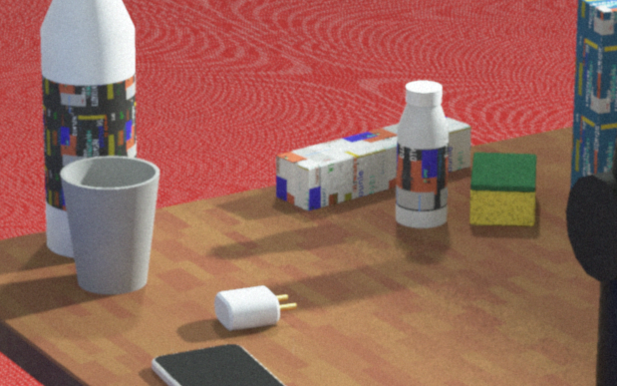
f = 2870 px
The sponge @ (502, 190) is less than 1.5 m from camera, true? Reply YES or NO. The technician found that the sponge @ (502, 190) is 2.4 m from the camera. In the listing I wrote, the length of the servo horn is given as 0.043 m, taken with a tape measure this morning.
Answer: NO
